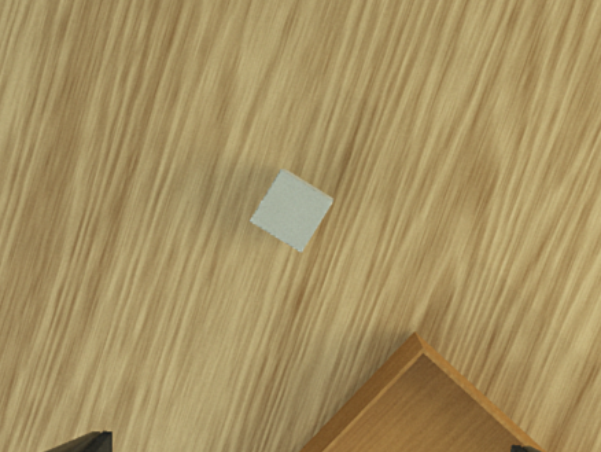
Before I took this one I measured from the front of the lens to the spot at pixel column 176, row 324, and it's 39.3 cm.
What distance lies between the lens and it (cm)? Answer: 39.3 cm
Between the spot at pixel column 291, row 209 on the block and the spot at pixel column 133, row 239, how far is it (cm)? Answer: 10.3 cm
